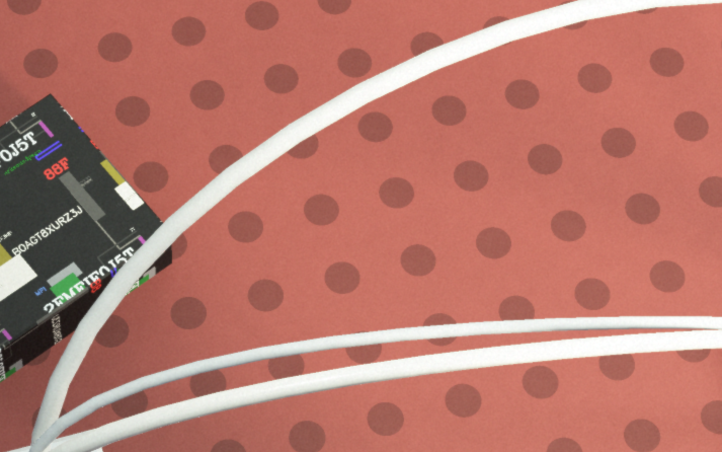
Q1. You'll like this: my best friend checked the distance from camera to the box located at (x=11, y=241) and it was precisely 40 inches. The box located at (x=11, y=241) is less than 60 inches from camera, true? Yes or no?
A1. Yes

